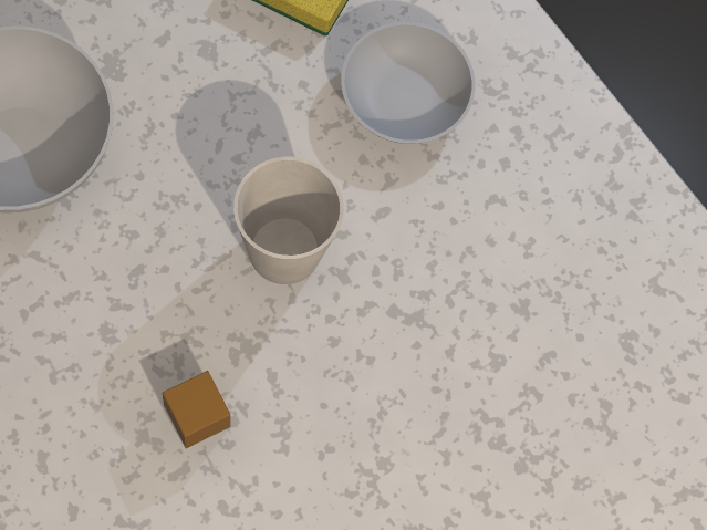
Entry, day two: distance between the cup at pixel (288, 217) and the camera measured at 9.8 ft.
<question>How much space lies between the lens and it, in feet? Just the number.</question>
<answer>9.8</answer>
